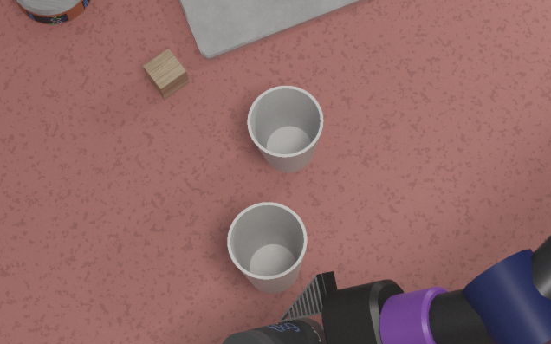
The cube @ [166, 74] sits 163.8 centimetres from the camera.
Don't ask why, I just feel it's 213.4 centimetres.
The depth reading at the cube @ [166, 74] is 163.8 centimetres.
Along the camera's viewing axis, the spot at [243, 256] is 156.8 centimetres out.
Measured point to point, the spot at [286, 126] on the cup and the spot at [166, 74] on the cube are 13.7 centimetres apart.
